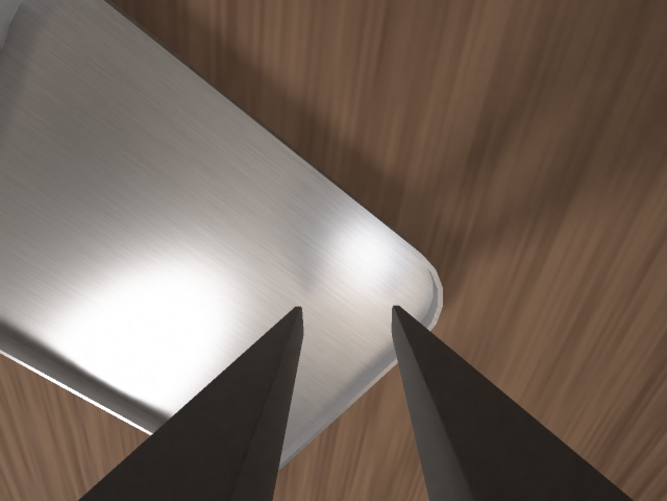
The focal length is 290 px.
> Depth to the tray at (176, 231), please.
It's about 11.9 cm away.
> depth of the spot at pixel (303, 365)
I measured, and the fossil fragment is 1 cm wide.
Approximately 13.9 cm.
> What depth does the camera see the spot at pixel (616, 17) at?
About 9 cm.
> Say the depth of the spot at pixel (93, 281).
The depth is 13 cm.
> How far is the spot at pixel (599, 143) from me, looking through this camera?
Roughly 10.2 cm from the viewpoint.
